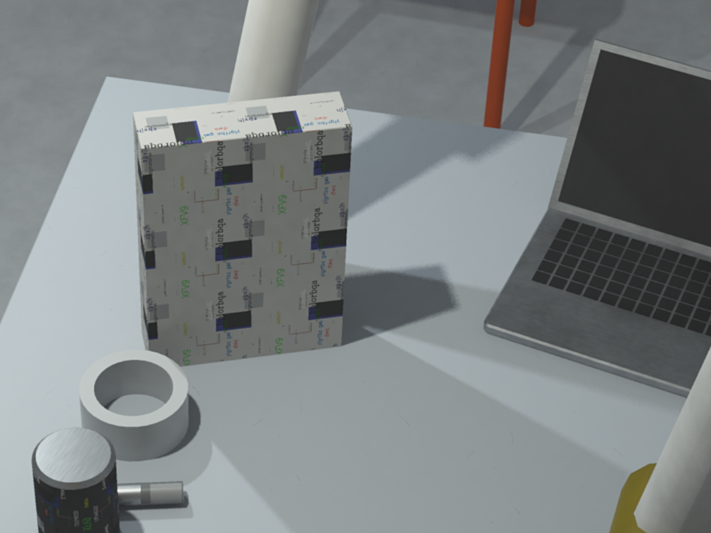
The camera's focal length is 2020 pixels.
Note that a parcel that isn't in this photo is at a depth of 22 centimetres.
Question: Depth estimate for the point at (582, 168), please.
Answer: It's 220 centimetres away.

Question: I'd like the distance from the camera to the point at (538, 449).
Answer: Around 197 centimetres.

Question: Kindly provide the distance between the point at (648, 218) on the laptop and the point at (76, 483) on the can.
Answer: 74 centimetres or so.

